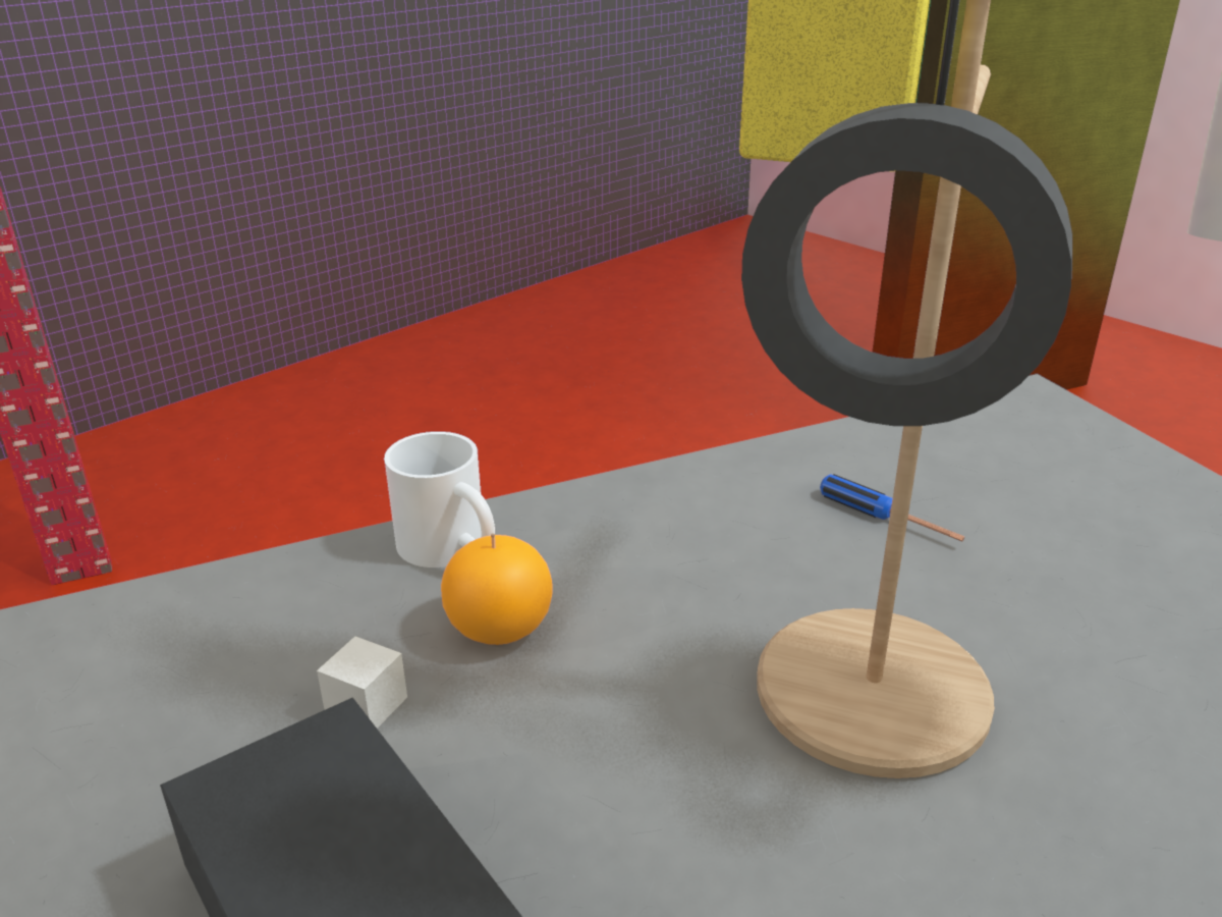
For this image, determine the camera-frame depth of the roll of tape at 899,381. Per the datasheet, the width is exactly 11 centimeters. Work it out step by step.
Physical size = 11.0 cm, as given
Edges: (742, 264), (1071, 264)
Size in the image = 1071 - 742 = 329 px
Focal length ≈ 1060 px
Depth = focal length · physical size / size in the image = 1060 · 11.0 / 329 = 35.4 cm
